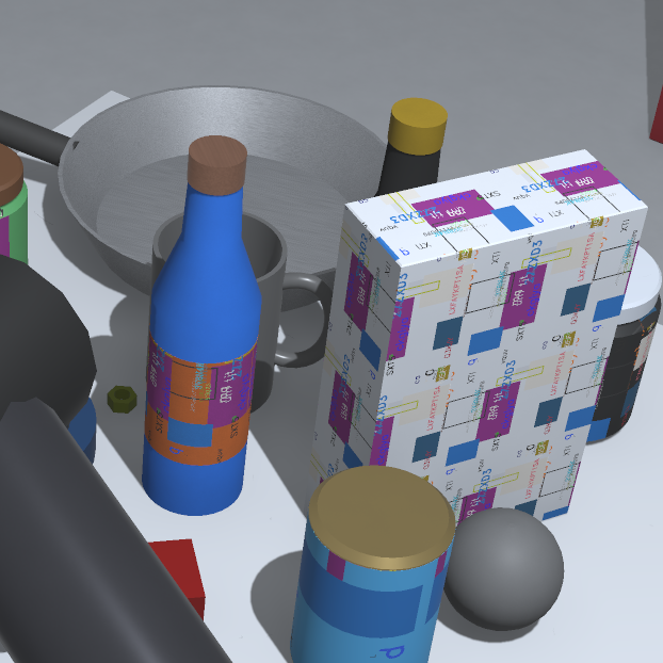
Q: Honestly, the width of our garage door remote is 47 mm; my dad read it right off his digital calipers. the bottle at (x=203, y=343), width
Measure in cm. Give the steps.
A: Distance from the camera ≈ 98.6 cm
Opposite edges: (151, 322), (258, 328)
Apparent size = √((258 - 151)² + (328 - 322)²) = 107 px
Focal length ≈ 1830 px
Actual size = distance from the camera × apparent size / focal length = 98.6 × 107 / 1830 = 5.8 cm
